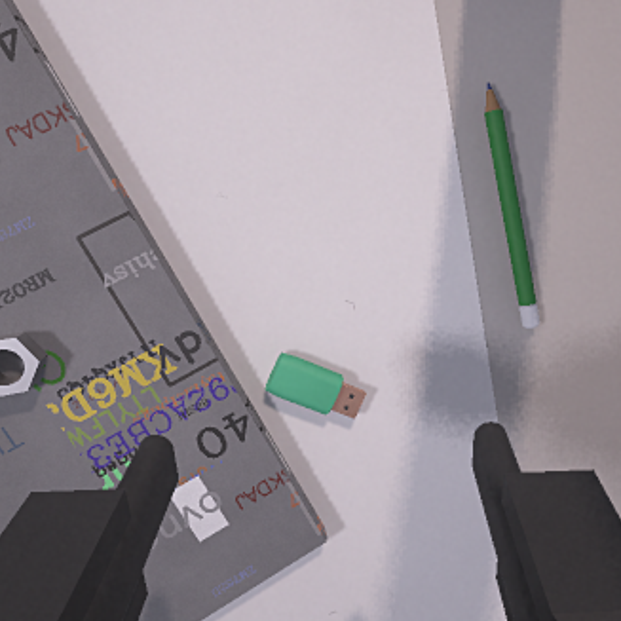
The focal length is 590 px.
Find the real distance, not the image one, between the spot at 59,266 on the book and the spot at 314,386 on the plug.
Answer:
~105 mm
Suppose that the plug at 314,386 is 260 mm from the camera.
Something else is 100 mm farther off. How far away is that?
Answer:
It works out to 360 mm.
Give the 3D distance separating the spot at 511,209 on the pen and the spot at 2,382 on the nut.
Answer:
Straight line: 219 mm.
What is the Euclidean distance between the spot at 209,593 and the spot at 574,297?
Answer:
I get 215 mm.
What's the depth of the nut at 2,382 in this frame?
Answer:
235 mm from the camera.
